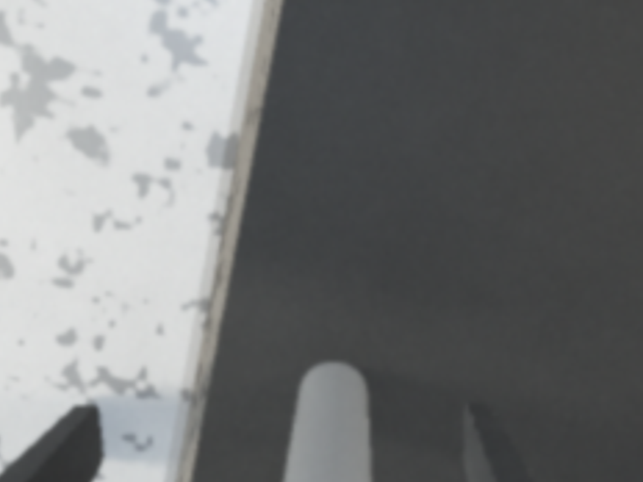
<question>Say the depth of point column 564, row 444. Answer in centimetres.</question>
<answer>About 93.9 cm</answer>
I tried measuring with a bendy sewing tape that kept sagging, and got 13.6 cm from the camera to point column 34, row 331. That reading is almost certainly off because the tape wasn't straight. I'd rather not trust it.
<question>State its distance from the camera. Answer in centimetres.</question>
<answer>About 14.4 cm</answer>
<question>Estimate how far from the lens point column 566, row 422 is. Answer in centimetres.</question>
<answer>About 93.1 cm</answer>
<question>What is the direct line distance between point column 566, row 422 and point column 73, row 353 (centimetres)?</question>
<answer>About 90.5 cm</answer>
